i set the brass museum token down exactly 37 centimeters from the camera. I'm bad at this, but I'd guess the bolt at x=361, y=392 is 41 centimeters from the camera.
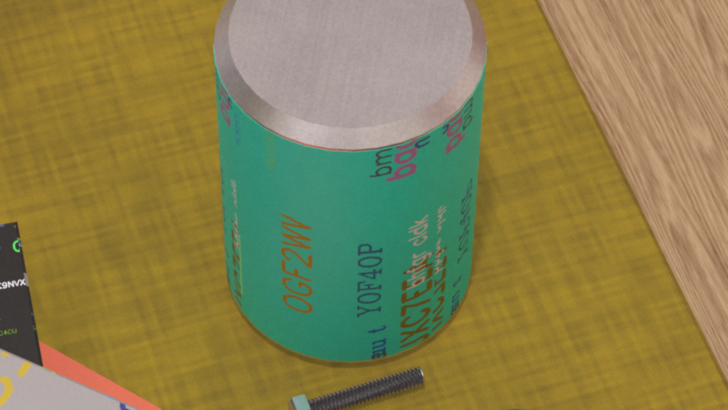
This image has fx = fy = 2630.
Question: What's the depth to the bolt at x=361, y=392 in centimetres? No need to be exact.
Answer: Around 76 centimeters.

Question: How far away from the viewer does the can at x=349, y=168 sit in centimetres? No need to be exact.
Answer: Around 70 centimeters.

